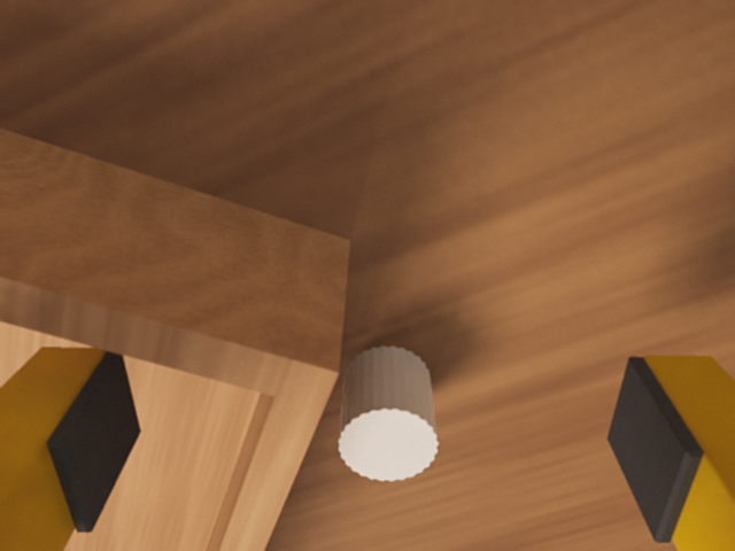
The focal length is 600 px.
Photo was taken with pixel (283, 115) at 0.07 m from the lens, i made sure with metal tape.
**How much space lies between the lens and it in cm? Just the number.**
7

